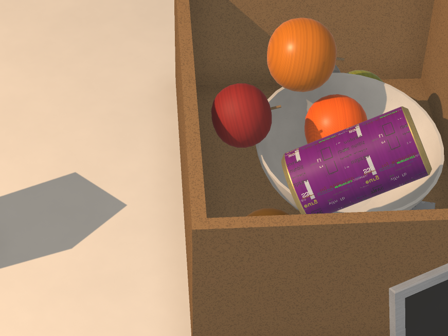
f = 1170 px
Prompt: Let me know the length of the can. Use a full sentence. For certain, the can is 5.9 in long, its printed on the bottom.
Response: The longest visible dimension of the can is 5.9 in.

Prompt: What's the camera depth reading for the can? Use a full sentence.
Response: The depth of the can is 49.5 in.

